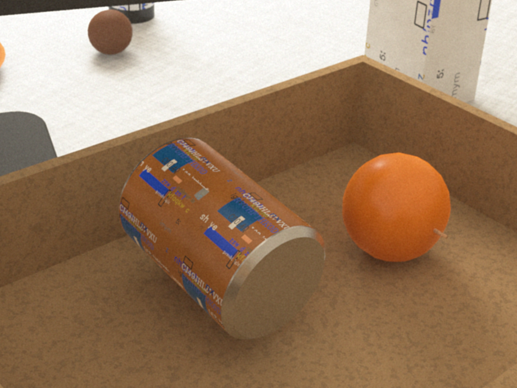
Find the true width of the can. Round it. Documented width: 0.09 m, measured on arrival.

0.09 m

